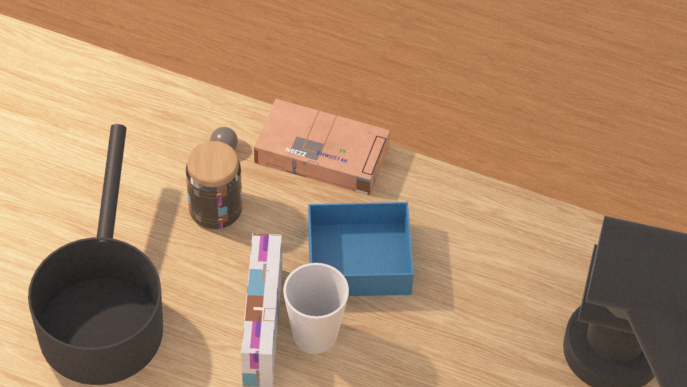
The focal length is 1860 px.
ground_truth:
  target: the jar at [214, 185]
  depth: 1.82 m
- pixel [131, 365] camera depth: 1.77 m
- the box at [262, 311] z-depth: 1.76 m
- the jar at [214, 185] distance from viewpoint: 1.82 m
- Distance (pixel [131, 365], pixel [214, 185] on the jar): 0.19 m
